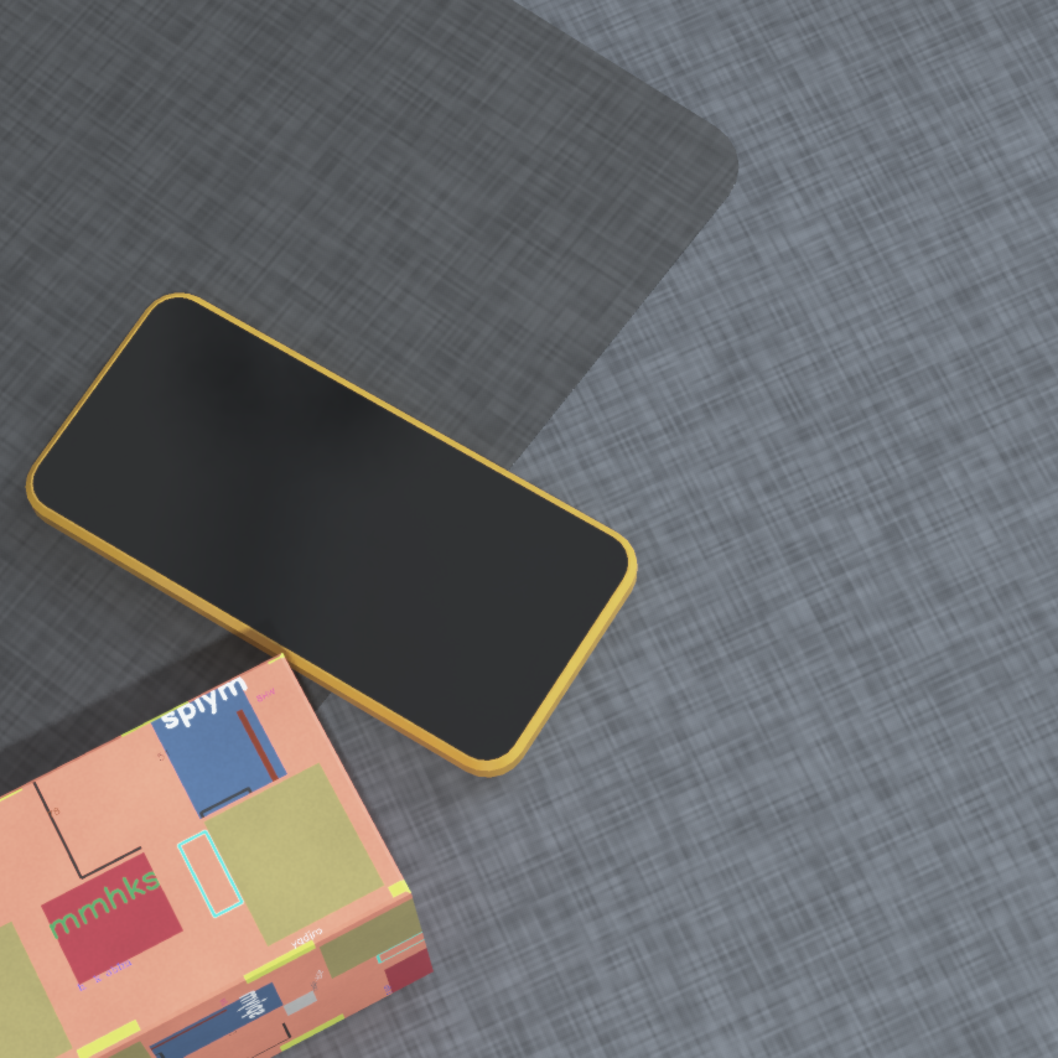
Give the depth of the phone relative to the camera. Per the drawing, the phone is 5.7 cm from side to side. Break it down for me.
Physical span = 5.7 cm, as given
Opposite edges: (260, 649), (400, 411)
Span in pixels = sqrt((400 - 260)**2 + (649 - 411)**2) = 276 px
Focal length ~ 3200 px
Depth = focal length * physical span / span in pixels = 3200 * 5.7 / 276 = 66.1 cm
